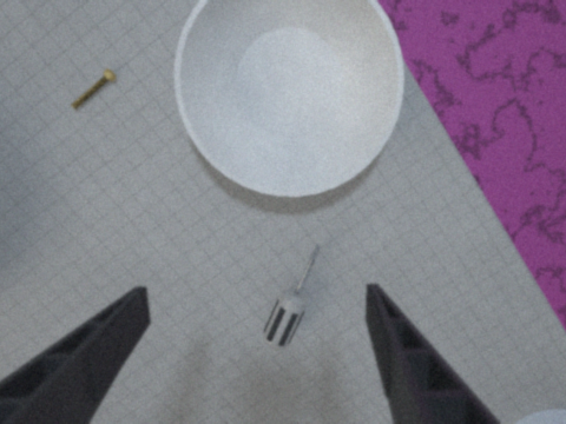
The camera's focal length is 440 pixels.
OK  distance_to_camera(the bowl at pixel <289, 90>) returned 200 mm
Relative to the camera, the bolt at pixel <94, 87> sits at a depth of 201 mm.
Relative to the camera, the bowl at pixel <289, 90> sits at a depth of 200 mm.
